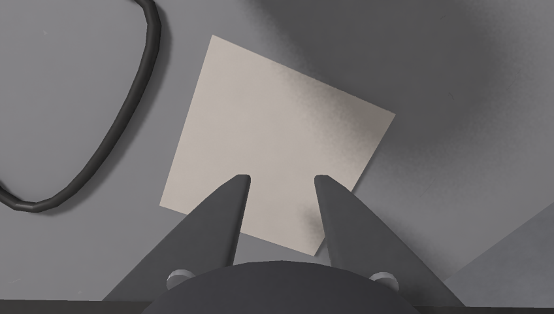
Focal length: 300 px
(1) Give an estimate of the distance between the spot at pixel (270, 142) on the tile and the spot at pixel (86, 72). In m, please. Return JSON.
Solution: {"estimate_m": 0.102}
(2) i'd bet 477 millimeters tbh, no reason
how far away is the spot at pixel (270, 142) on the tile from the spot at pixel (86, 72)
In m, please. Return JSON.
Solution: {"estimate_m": 0.102}
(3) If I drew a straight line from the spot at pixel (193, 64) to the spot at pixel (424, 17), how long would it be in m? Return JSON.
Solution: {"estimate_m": 0.117}
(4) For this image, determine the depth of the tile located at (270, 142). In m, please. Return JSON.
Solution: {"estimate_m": 0.167}
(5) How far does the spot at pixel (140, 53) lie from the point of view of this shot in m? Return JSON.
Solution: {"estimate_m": 0.151}
